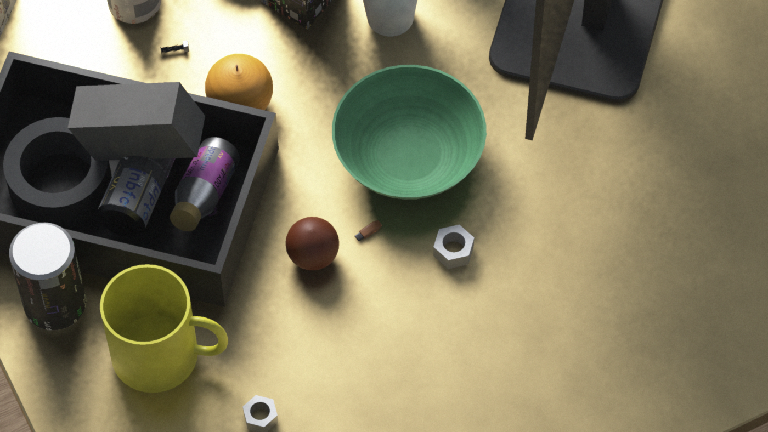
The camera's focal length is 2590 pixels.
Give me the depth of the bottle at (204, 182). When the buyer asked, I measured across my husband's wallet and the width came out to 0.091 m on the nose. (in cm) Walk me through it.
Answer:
Real size ≈ 4.4 cm
Edges: (184, 174), (221, 195)
Size in pixels = sqrt((221 - 184)^2 + (195 - 174)^2) = 43 px
Distance from the camera = focal length * real size / size in pixels = 2590 * 4.4 / 43 = 265.0 cm
